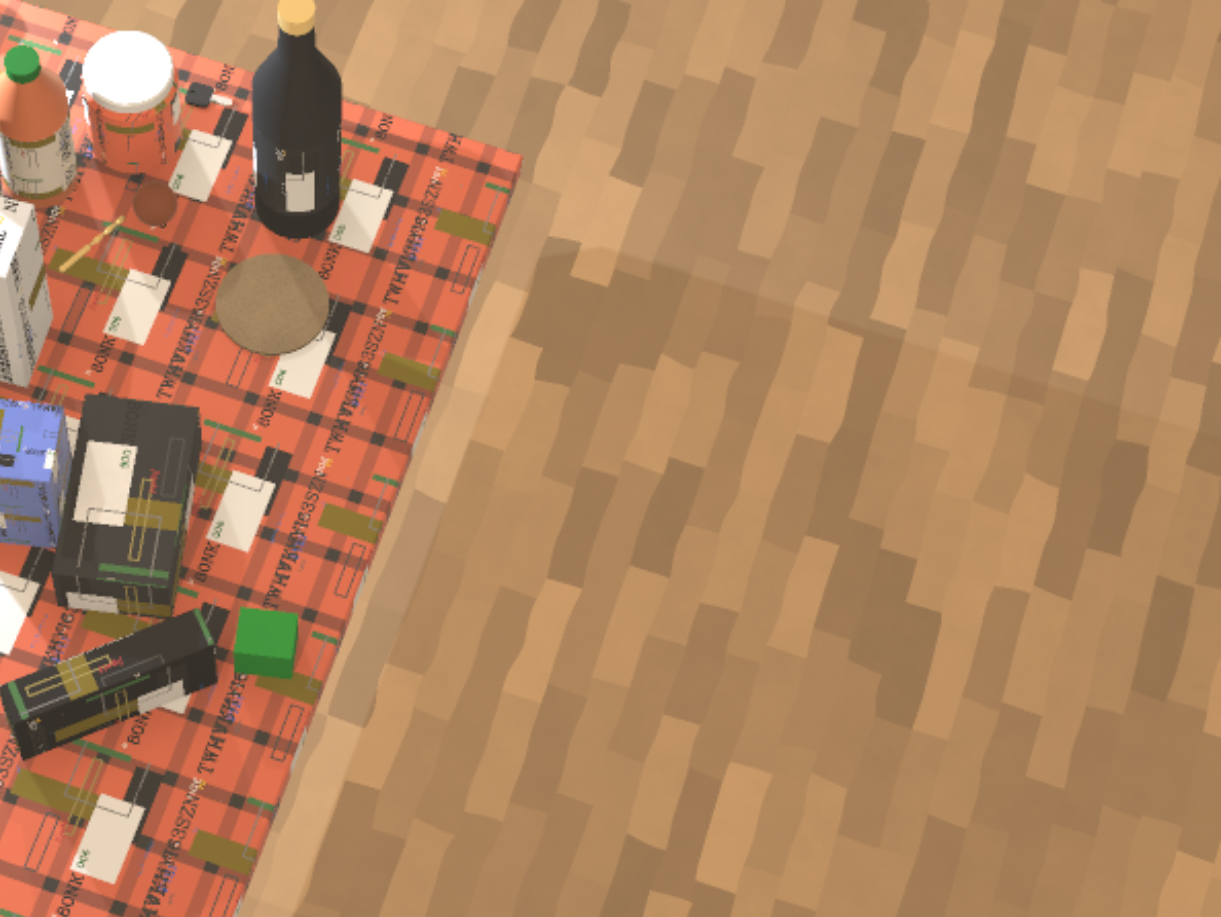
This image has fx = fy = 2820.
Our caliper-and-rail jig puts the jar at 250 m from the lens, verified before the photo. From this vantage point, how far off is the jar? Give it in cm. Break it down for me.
250 m can't be right, so I'll go by the picture.
Physical span ≈ 12.8 cm
Edge pixels: (125, 31), (138, 172)
Span in pixels = √((138 − 125)² + (172 − 31)²) = 142 px
Distance from the camera = focal length × physical span / span in pixels = 2820 × 12.8 / 142 = 254.2 cm
